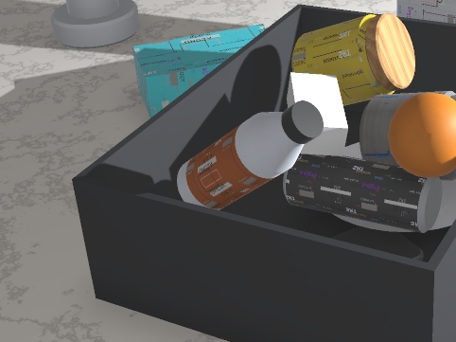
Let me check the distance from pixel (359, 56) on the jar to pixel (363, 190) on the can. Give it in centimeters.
14.8 cm
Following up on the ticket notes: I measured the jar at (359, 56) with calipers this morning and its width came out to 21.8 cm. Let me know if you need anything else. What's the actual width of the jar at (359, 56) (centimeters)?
21.8 cm
